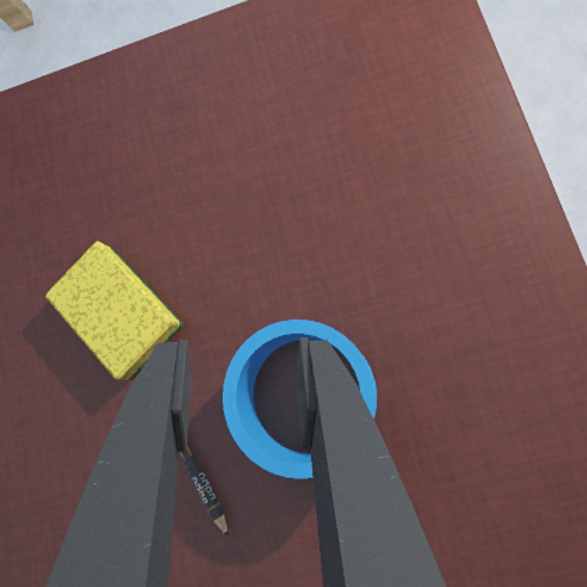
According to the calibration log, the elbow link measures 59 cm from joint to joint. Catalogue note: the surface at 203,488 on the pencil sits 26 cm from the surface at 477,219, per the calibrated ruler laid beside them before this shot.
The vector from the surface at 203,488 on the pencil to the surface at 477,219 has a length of 26 cm.
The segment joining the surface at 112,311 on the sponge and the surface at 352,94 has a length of 24 cm.
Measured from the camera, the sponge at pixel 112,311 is 40 cm away.
